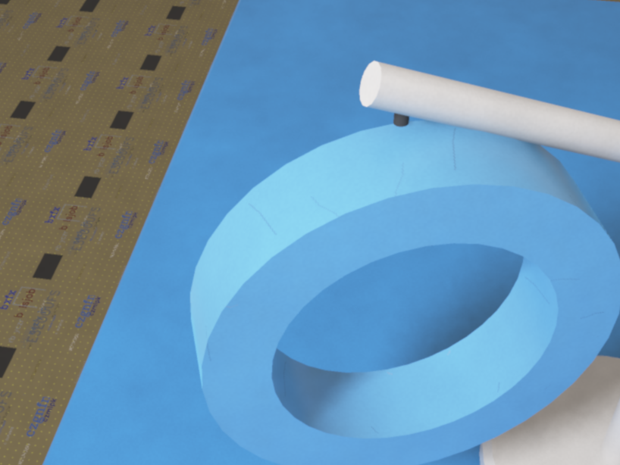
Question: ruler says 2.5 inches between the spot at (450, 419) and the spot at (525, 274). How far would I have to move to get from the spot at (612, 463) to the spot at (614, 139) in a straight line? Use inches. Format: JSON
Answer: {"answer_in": 8.6}

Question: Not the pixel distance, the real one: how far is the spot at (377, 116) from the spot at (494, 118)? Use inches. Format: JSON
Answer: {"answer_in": 16.6}

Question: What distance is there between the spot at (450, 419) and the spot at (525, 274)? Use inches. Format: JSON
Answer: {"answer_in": 2.5}

